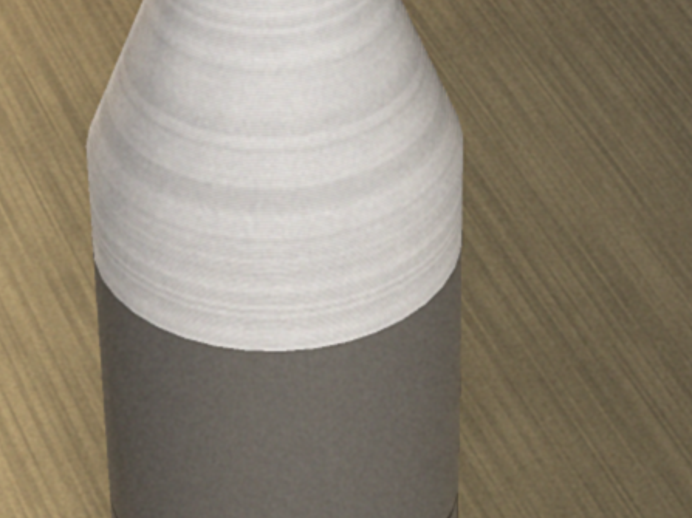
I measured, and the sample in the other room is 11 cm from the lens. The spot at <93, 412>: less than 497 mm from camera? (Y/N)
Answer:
N
